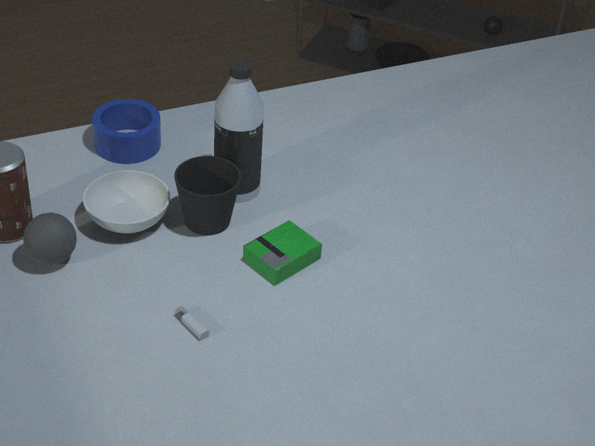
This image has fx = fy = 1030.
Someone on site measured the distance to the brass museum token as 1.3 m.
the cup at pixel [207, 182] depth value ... 1.4 m
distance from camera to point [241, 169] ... 1.4 m
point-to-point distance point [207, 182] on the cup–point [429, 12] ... 1.8 m
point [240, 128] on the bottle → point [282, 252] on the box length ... 0.2 m
